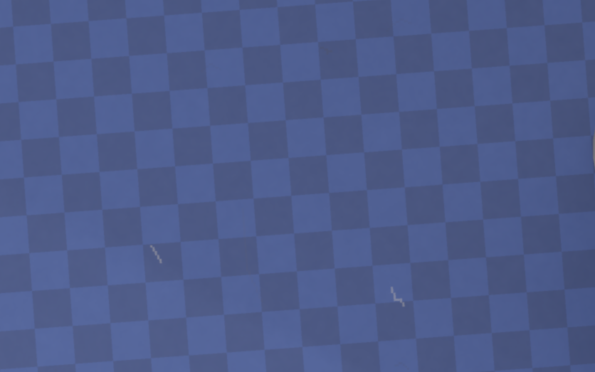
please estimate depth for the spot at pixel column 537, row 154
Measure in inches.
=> about 21 inches
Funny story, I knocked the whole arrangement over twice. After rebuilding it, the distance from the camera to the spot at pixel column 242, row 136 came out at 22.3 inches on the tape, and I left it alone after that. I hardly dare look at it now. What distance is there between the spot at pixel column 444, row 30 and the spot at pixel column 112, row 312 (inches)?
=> about 4.2 inches
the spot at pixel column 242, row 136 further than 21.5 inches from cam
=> yes
